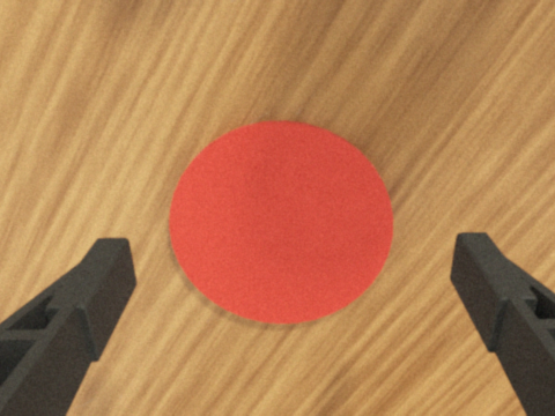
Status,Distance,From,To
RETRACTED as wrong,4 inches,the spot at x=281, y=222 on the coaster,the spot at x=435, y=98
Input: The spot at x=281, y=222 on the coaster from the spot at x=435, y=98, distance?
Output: Just about 3 inches.
